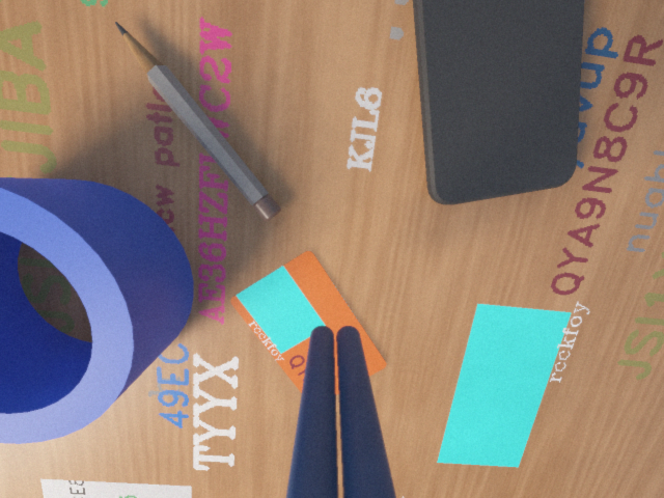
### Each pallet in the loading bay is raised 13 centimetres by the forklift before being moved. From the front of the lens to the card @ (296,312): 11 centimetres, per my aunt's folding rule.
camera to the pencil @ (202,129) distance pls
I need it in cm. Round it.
around 9 centimetres

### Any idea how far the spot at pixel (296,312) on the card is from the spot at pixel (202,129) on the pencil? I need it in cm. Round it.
around 7 centimetres

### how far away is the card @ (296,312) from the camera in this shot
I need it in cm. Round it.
11 centimetres

